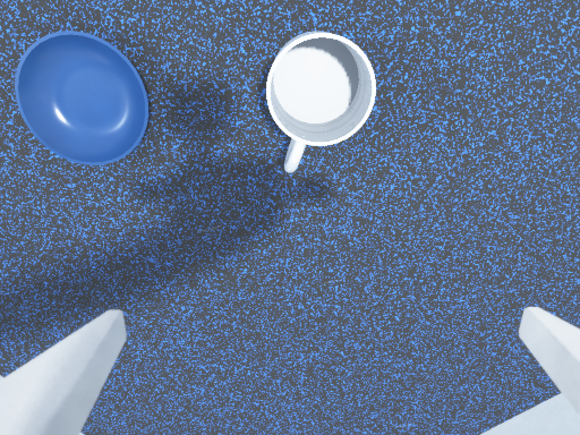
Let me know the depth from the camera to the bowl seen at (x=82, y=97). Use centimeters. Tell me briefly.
About 41.4 cm from the camera.

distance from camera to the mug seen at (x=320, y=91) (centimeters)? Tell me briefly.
Around 41.1 cm.

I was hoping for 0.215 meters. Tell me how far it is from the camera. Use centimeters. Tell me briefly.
Approximately 41.1 cm.

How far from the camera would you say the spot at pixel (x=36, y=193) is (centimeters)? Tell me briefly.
Maybe 45.7 cm.

